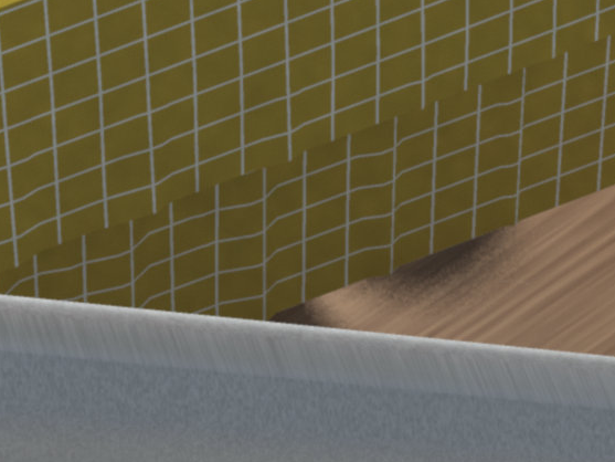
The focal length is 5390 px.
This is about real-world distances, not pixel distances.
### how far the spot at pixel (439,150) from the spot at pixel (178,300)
~0.3 ft

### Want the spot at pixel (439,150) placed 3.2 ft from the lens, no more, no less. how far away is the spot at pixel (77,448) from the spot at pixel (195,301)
~2.2 ft

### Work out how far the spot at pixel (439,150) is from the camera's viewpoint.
~6.2 ft

